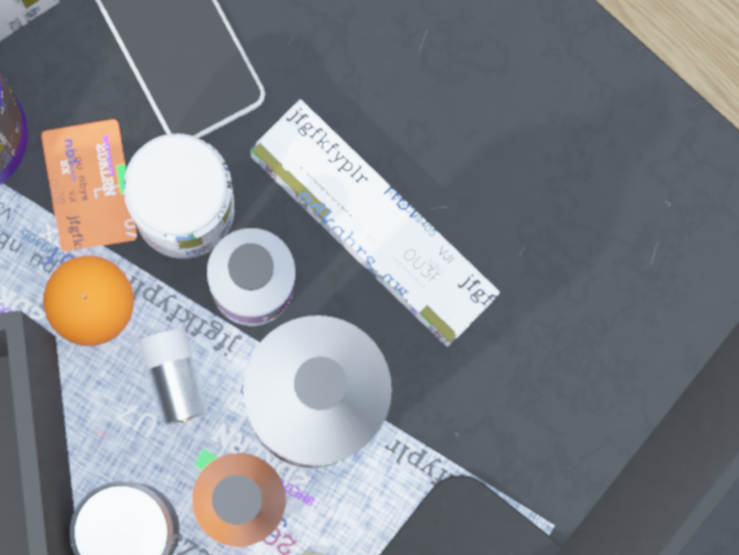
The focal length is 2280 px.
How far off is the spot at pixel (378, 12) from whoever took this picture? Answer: 5.3 ft
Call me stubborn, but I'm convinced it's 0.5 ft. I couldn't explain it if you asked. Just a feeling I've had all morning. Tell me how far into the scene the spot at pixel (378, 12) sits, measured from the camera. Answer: 5.3 ft
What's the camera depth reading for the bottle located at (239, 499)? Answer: 4.4 ft
